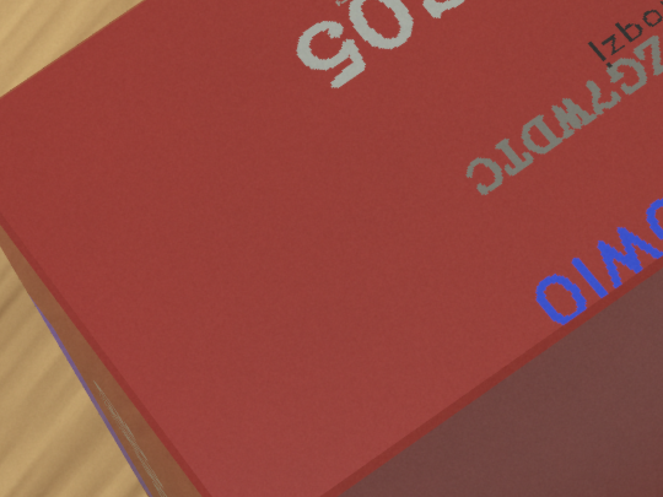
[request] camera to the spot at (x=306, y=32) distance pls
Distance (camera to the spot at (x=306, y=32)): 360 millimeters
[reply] I'll go with the given 360 millimeters.
